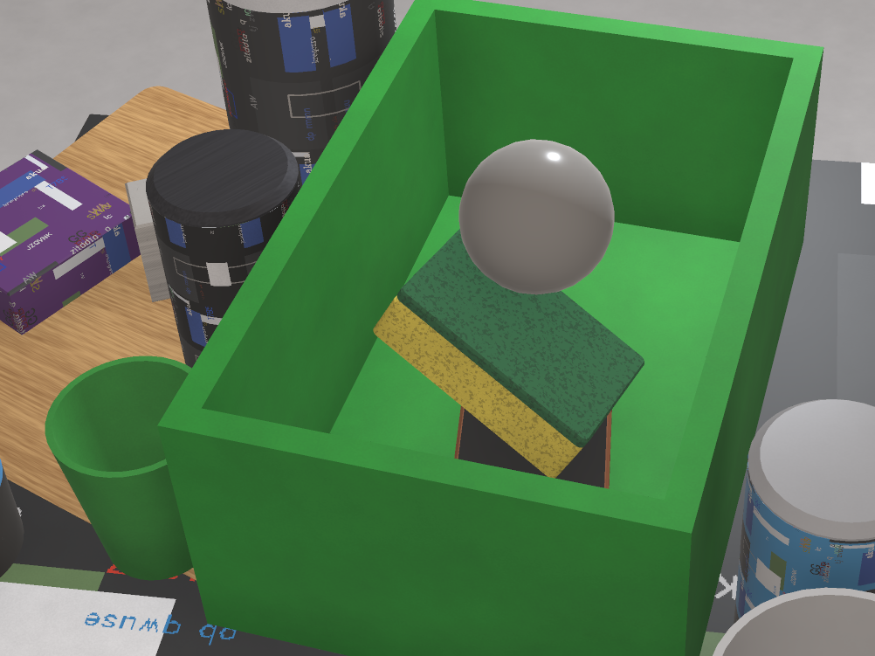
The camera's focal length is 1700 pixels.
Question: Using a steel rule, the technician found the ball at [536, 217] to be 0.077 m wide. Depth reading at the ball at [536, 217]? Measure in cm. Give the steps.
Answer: Actual size: about 7.7 cm (from the question)
Edge pixels: (463, 192), (609, 241)
Size in pixels = sqrt((609 - 463)^2 + (241 - 192)^2) = 154 px
Depth = focal length * actual size / size in pixels = 1700 * 7.7 / 154 = 85.0 cm
